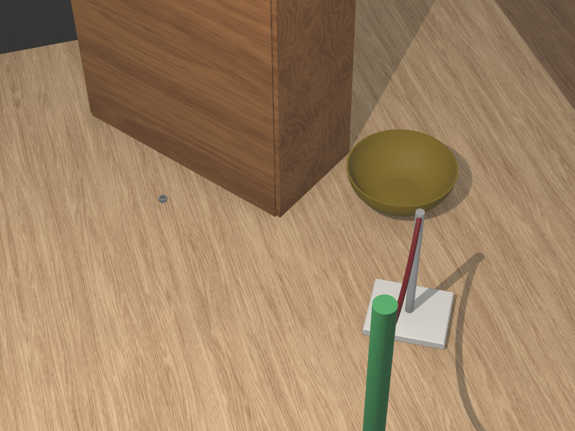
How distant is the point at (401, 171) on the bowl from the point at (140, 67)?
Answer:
0.46 meters
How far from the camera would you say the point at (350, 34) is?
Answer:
1.71 meters
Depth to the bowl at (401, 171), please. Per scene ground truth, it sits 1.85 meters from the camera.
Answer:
1.85 meters
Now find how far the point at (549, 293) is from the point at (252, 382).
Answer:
0.47 meters
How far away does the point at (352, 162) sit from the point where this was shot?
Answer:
1.81 meters
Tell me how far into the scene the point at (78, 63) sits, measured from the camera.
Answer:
2.06 meters
